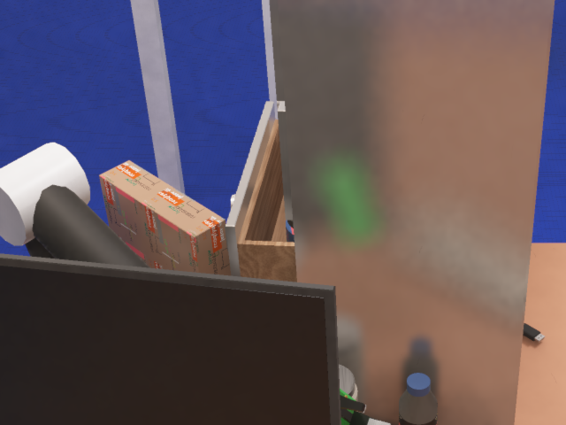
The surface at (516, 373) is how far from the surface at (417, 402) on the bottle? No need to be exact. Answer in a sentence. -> My estimate is 14 cm.
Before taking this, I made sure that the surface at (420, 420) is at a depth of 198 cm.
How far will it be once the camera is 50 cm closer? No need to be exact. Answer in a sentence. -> Going by the figure you gave, it's 148 cm.
